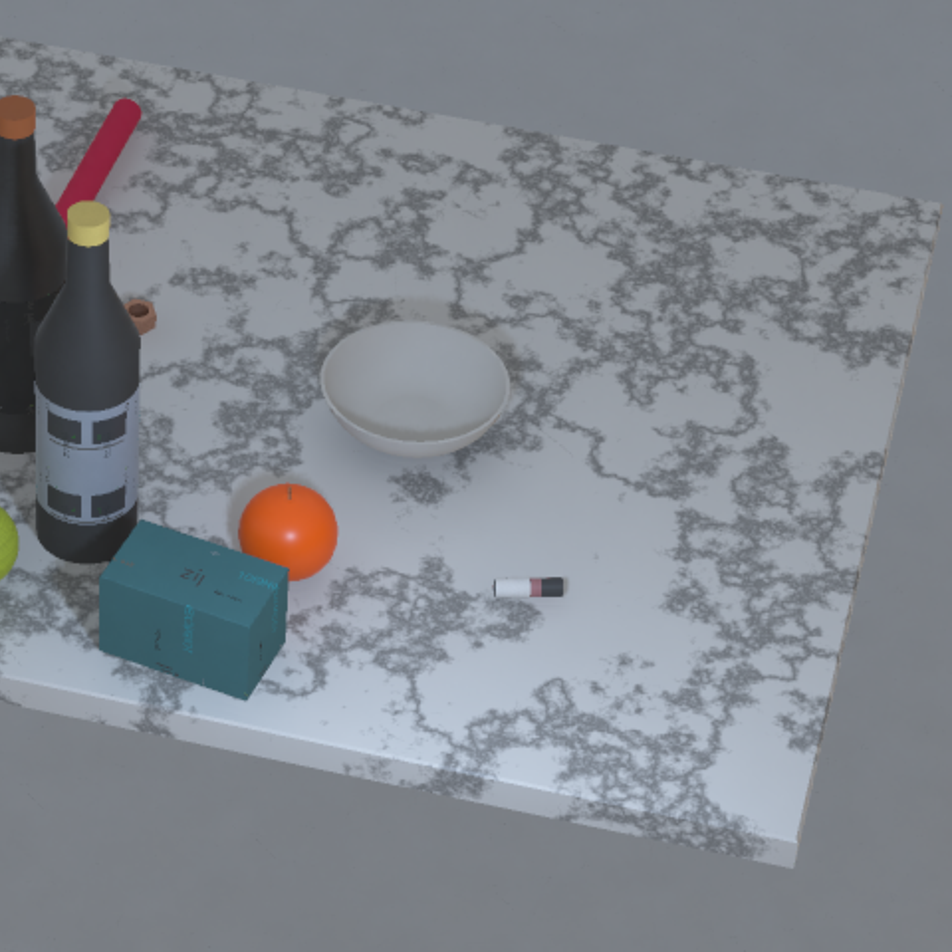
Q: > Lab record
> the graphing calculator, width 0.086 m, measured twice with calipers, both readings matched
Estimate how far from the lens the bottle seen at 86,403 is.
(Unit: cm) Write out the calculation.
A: Actual size ≈ 7.4 cm
Opposite edges: (36, 381), (139, 381)
Size in pixels = 139 - 36 = 103 px
Focal length ≈ 4230 px
Distance = focal length * actual size / size in pixels = 4230 * 7.4 / 103 = 303.9 cm
